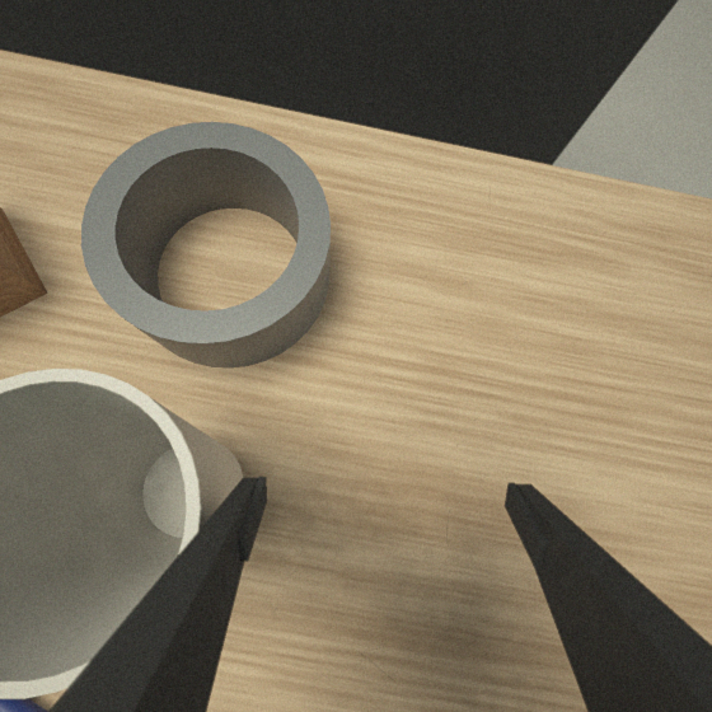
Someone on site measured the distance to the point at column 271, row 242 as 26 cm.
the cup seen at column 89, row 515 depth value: 17.6 cm
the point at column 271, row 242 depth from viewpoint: 26 cm
